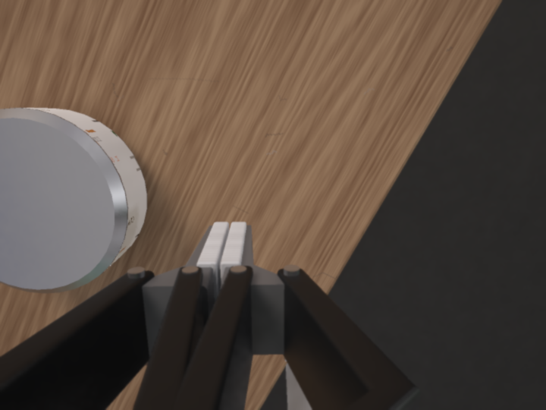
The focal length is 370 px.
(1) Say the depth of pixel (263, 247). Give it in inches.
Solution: 8
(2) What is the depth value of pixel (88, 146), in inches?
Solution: 6.2
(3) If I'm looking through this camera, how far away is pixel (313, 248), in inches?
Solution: 8
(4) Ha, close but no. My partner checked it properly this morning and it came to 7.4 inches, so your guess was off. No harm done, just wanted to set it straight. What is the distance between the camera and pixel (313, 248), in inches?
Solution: 7.4
